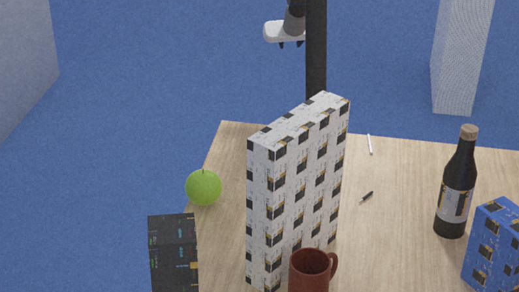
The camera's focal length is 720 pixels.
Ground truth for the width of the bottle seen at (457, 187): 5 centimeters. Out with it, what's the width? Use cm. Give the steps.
True span ≈ 5.0 cm (as stated)
There's nothing to calculate: the width is 5.0 cm.
